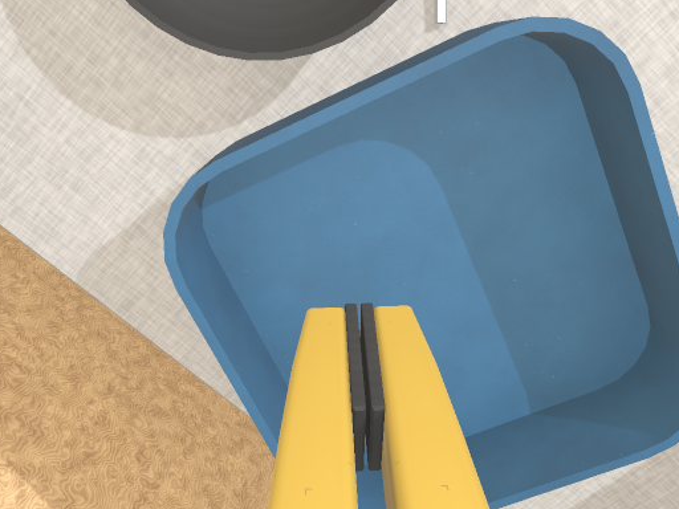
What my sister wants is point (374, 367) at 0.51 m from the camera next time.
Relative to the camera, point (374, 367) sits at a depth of 0.1 m.
